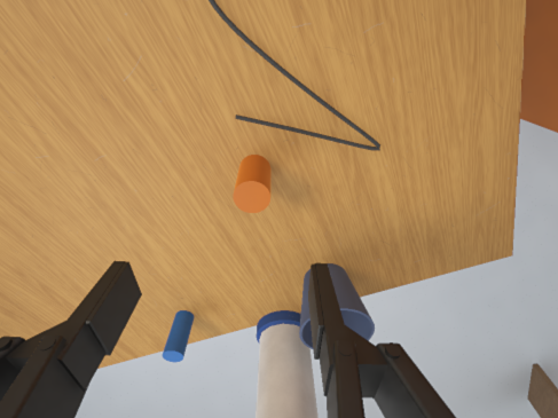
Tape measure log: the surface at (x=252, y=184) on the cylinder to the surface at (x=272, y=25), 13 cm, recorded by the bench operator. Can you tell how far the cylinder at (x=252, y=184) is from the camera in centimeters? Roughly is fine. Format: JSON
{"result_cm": 24}
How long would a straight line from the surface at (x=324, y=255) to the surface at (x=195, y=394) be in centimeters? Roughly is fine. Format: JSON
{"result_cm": 217}
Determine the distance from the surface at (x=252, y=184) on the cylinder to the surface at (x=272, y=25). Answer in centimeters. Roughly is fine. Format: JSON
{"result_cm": 13}
